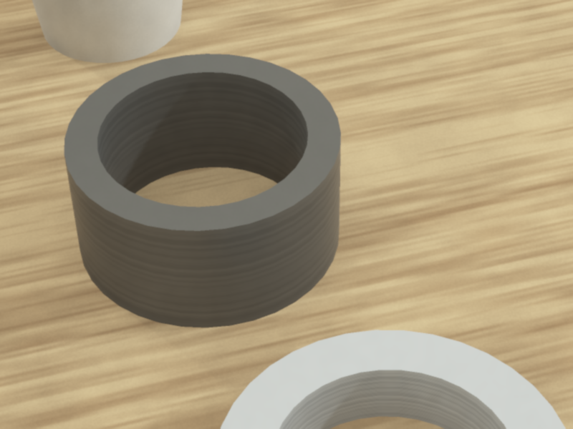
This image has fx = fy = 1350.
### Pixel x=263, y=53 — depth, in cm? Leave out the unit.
60.5

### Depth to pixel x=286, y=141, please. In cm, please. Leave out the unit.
52.1

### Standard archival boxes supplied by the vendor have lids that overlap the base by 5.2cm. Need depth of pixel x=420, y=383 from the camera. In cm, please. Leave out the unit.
44

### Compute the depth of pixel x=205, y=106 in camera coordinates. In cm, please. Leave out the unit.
52.7

